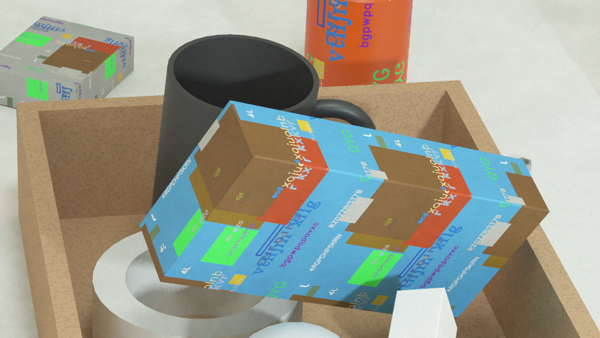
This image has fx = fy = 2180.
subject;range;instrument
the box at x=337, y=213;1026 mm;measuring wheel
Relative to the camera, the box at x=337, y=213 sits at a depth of 1026 mm.
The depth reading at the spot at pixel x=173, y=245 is 1017 mm.
